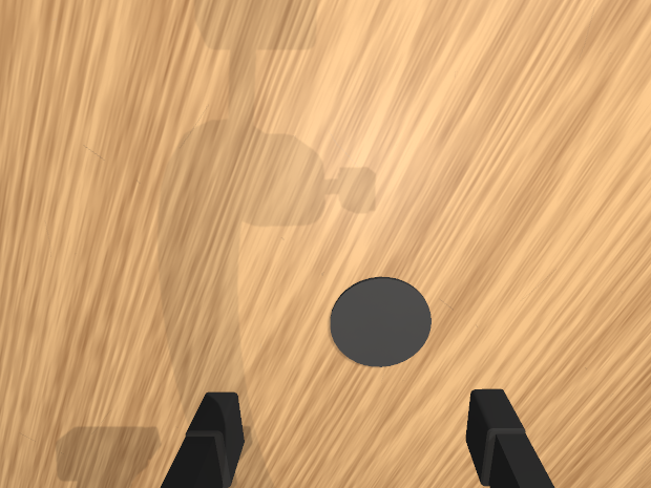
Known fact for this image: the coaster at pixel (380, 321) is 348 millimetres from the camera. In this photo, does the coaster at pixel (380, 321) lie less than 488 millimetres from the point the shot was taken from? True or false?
true

